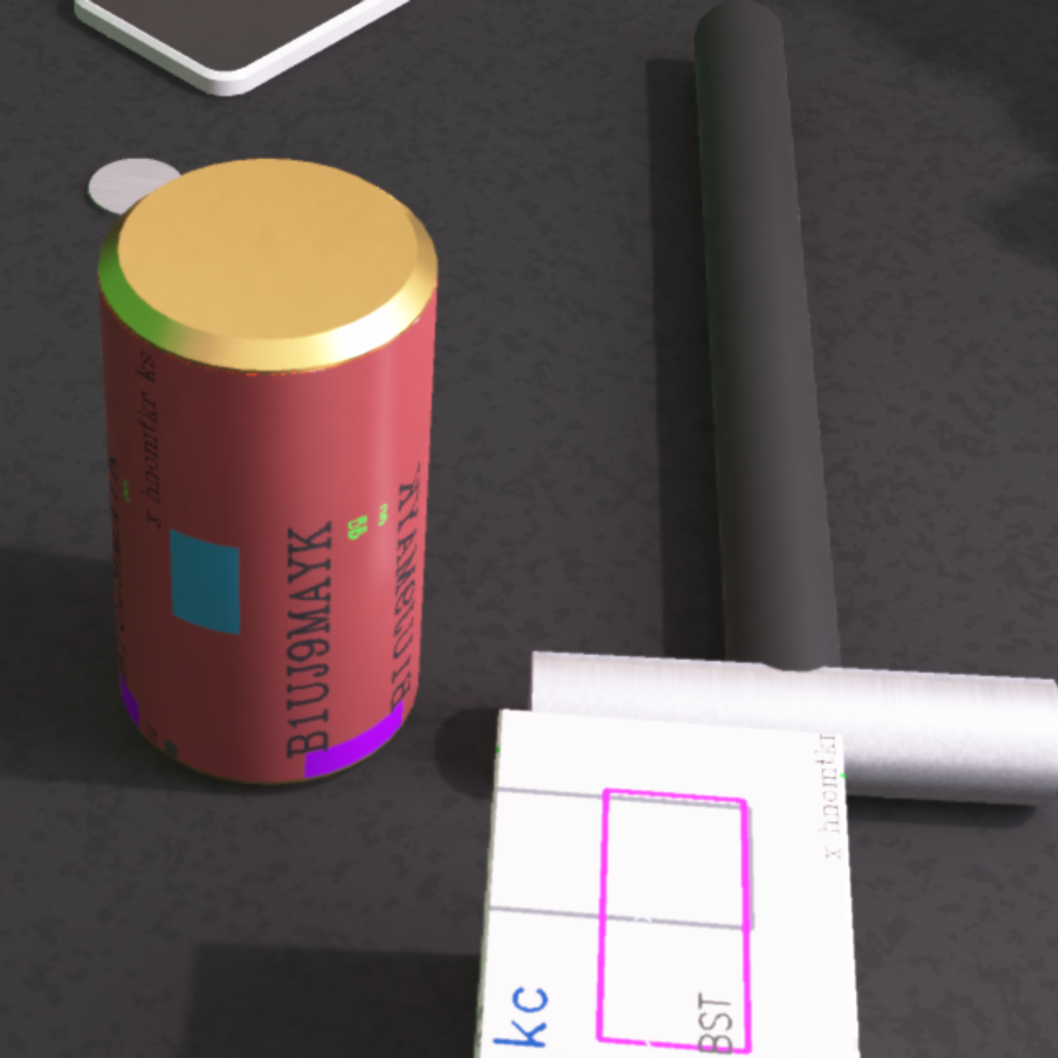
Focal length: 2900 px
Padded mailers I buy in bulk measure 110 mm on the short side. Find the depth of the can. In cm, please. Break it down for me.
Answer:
True span ≈ 6.4 cm
Endpoints: (109, 471), (427, 471)
Span in the image = 427 - 109 = 318 px
Depth = focal length · true span / span in the image = 2900 · 6.4 / 318 = 58.4 cm
